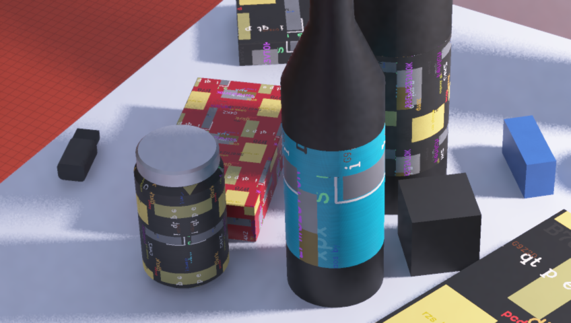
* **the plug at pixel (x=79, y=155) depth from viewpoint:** 1.5 m
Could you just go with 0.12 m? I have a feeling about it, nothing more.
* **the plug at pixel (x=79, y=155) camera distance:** 1.5 m
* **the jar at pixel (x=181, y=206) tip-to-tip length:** 0.13 m
